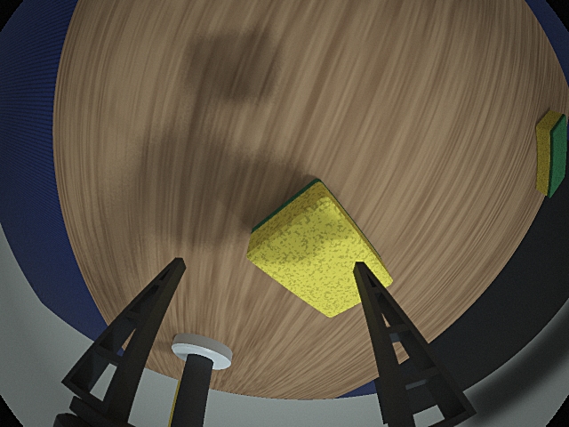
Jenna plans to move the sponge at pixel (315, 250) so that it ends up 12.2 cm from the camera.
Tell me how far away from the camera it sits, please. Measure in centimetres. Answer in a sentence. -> The depth at the sponge at pixel (315, 250) is 11.9 cm.
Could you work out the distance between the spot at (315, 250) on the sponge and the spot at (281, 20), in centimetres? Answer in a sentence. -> The distance from the spot at (315, 250) on the sponge to the spot at (281, 20) is 13.6 cm.
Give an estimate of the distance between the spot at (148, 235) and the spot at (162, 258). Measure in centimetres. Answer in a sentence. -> The segment joining the spot at (148, 235) and the spot at (162, 258) has a length of 2.6 cm.
